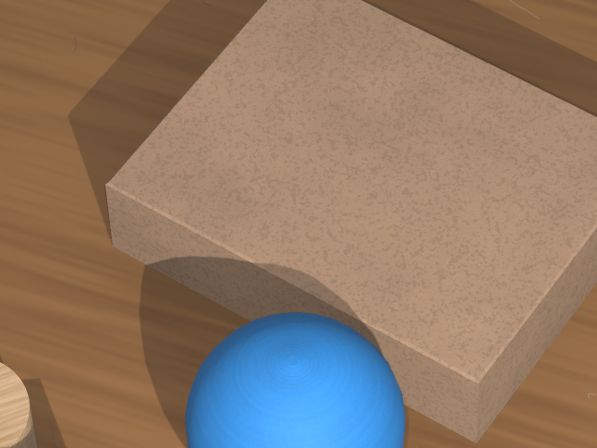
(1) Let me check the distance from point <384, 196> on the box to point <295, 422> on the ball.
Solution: 4.3 inches
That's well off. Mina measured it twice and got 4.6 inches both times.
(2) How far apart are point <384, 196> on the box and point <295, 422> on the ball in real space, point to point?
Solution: 4.6 inches
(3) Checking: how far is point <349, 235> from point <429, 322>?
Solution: 1.8 inches
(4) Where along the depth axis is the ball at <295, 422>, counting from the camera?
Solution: 41.6 inches
